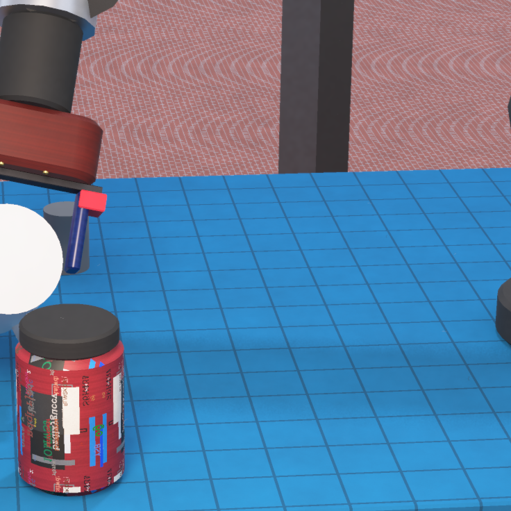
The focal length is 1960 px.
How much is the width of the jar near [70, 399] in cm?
Around 7 centimetres.
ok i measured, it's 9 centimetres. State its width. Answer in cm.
9 centimetres.
